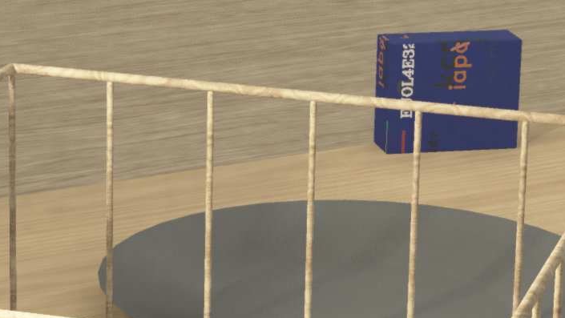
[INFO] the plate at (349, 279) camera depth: 1.4 metres.
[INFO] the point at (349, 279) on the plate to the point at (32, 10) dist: 3.9 metres.
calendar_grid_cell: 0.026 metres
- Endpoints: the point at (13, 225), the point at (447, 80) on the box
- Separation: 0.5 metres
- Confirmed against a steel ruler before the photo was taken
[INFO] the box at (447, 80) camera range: 1.7 metres.
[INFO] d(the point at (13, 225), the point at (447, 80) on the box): 0.5 metres.
